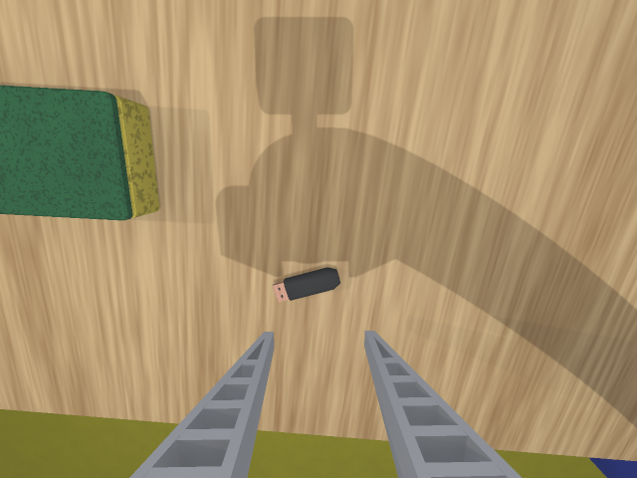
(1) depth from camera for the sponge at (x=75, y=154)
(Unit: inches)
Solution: Approximately 5.5 inches.
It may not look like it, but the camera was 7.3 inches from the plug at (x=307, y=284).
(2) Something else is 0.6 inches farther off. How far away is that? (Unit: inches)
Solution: 7.9 inches.
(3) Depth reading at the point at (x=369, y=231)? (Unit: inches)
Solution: Approximately 7.3 inches.
